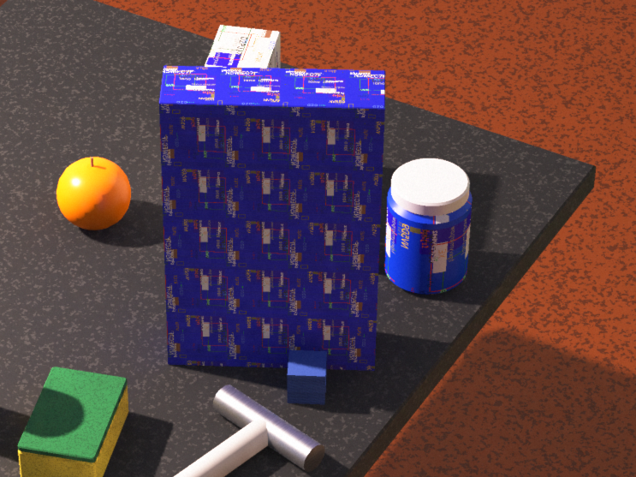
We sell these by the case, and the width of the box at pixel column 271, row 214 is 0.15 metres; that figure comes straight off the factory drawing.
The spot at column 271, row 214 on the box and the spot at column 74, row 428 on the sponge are 0.2 metres apart.
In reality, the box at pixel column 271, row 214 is 0.15 metres wide.
